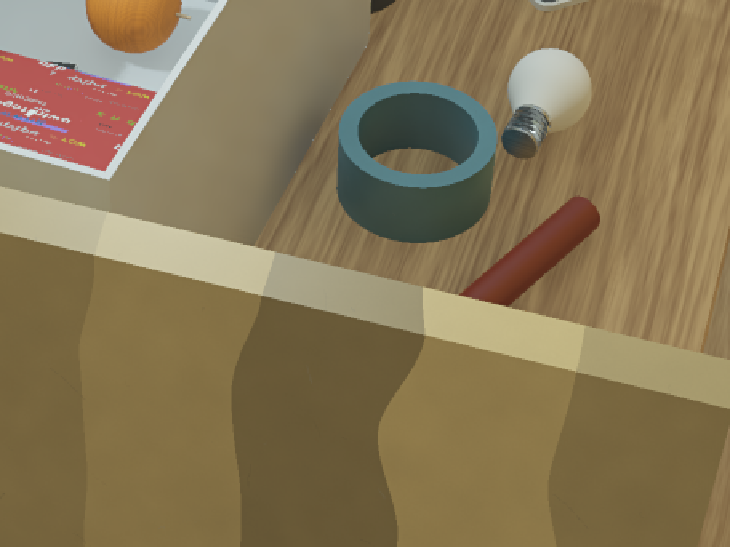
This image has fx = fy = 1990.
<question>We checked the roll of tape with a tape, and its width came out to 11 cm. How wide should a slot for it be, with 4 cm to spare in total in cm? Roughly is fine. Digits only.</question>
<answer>15</answer>
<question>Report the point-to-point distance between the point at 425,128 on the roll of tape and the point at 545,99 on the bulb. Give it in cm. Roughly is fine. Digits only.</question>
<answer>9</answer>
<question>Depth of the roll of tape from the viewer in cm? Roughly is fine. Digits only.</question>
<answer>148</answer>
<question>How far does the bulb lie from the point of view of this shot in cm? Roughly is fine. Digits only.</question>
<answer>147</answer>
